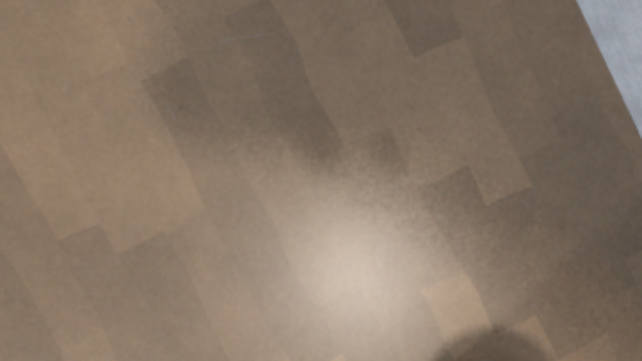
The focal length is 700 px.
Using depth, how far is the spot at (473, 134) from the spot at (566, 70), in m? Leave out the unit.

0.058

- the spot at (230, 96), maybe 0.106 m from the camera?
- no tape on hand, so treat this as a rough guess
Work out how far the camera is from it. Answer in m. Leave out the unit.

0.366

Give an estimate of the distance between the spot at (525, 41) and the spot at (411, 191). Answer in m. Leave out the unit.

0.097

